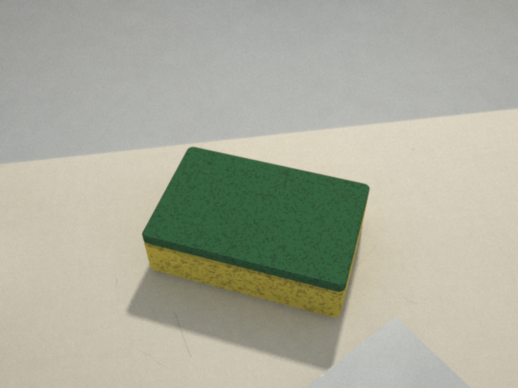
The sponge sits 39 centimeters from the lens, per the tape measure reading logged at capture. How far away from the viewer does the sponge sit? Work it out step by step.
Depth = 39.0 cm (your figure)
There's nothing to calculate: the depth is 39.0 cm.
